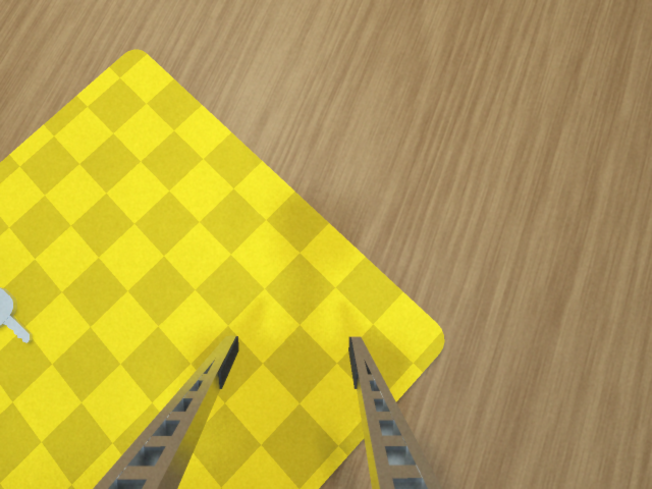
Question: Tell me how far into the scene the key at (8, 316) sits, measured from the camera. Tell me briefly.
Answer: 222 millimetres or so.

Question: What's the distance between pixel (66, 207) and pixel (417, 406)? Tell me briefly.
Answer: Looks like 284 millimetres.

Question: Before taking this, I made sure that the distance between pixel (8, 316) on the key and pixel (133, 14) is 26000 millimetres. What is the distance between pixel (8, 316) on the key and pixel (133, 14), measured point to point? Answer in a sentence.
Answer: Roughly 255 millimetres. The 26000 millimetres figure must have the wrong number or unit.

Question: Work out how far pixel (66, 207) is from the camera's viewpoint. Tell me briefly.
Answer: Depth: 238 millimetres.

